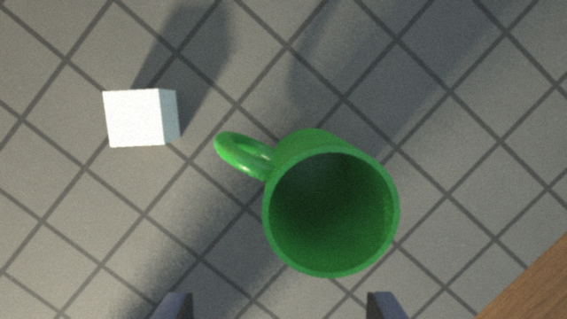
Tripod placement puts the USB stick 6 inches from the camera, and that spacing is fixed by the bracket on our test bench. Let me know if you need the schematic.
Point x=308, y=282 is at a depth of 11 inches.
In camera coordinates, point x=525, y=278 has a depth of 45 inches.
